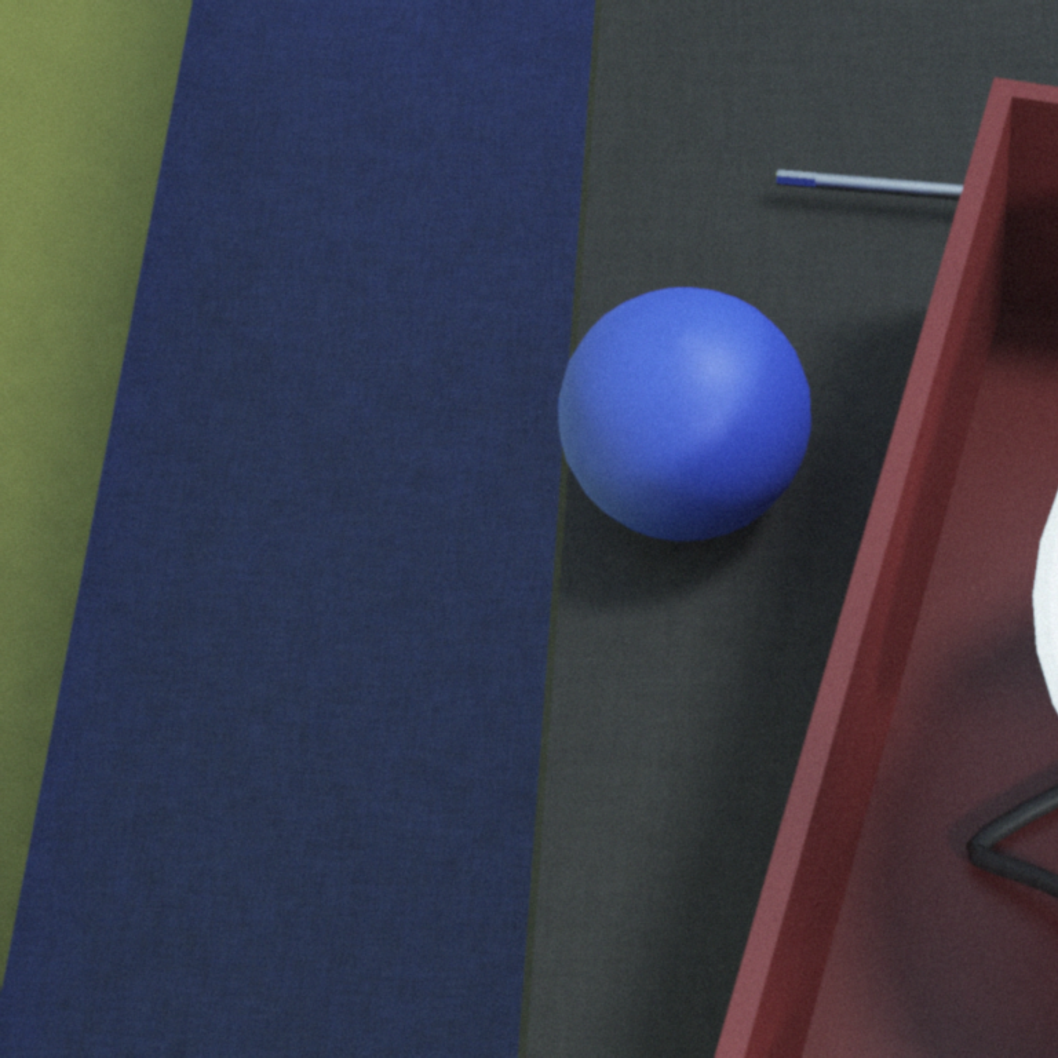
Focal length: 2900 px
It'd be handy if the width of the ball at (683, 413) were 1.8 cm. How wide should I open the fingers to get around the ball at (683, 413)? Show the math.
Depth: about 64.0 cm
Opposite edges: (595, 325), (773, 503)
Size in the image = sqrt((773 - 595)^2 + (503 - 325)^2) = 252 px
Physical size = depth * size in the image / focal length = 64.0 * 252 / 2900 = 5.6 cm
